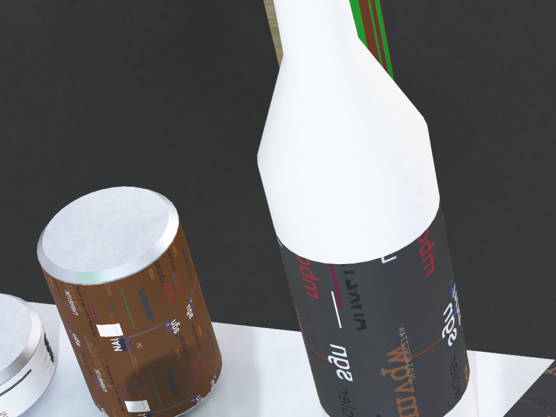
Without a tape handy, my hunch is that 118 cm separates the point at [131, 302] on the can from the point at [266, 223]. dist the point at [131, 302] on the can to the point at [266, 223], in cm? 144.8
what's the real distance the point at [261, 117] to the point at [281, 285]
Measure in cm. 39.2
